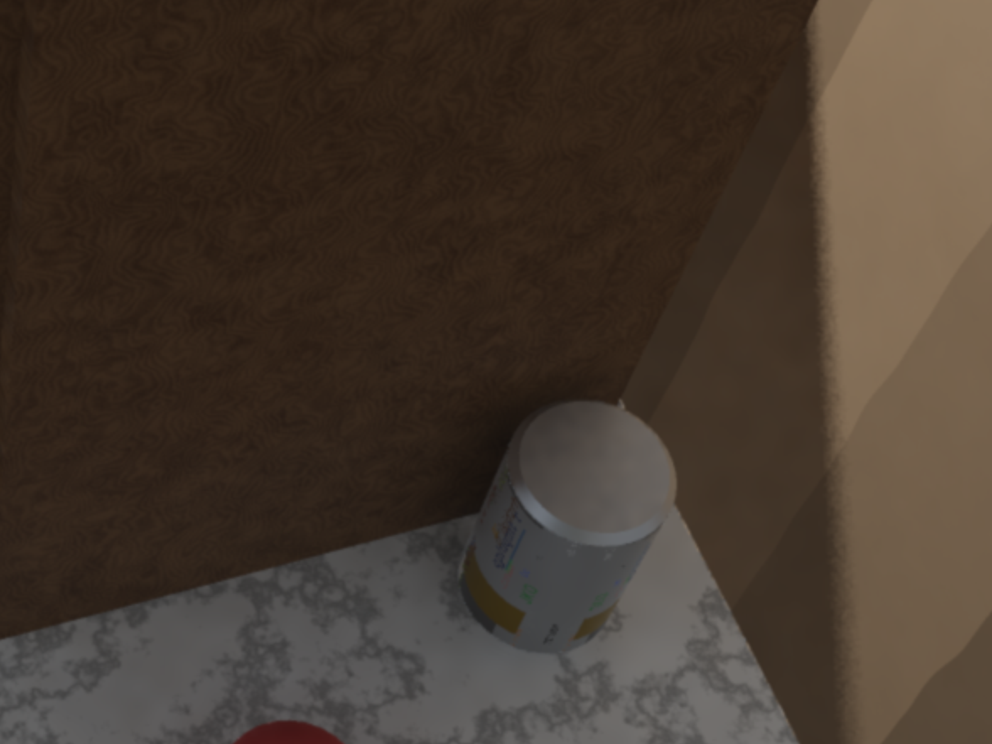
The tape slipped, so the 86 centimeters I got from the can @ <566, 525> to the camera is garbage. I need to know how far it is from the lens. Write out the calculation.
Real span: about 7.1 cm
Edge pixels: (487, 493), (640, 560)
Apparent span = sqrt((640 - 487)^2 + (560 - 493)^2) = 167 px
Focal length: about 2260 px
Distance from the camera = focal length * real span / apparent span = 2260 * 7.1 / 167 = 96.1 cm
